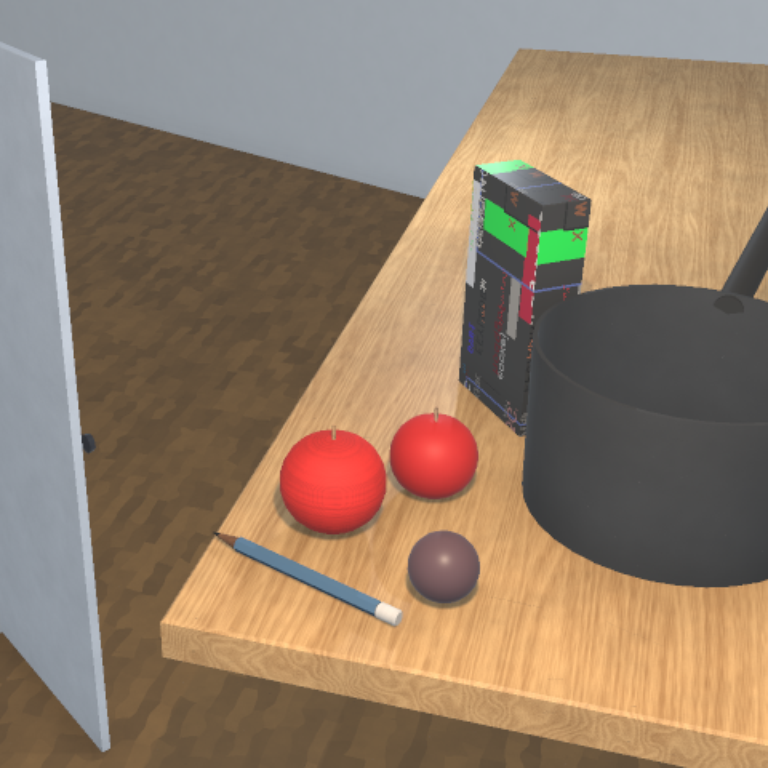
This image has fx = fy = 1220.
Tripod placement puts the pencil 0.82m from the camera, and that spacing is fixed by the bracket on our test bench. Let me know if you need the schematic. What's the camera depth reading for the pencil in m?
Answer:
The camera is 0.82m from the pencil.
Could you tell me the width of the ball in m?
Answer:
0.045m wide.
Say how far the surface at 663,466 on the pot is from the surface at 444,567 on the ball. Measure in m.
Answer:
0.156m
